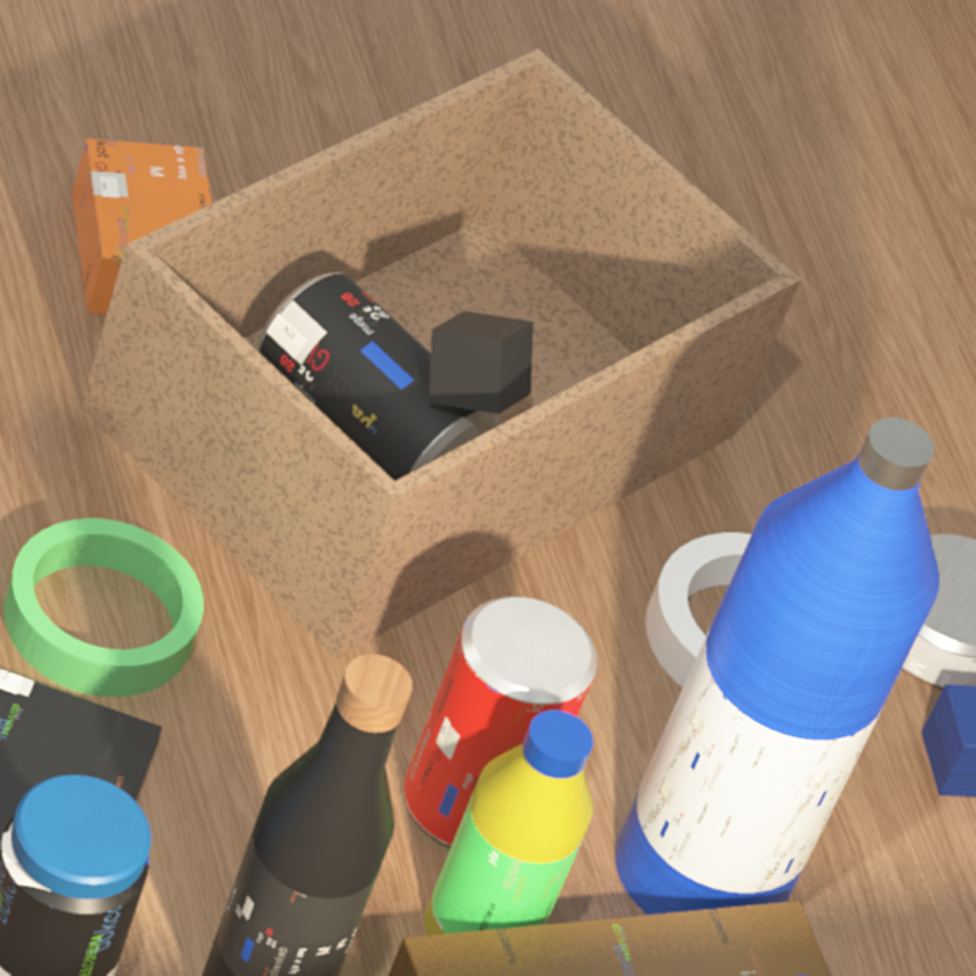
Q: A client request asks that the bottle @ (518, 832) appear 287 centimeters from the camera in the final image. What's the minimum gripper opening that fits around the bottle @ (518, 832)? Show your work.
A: Distance from the camera ≈ 217.2 cm
Opposite edges: (467, 811), (573, 854)
Span in pixels = √((573 − 467)² + (854 − 811)²) = 114 px
Focal length ≈ 4690 px
True span = distance from the camera × span in pixels / focal length = 217.2 × 114 / 4690 = 5.3 cm
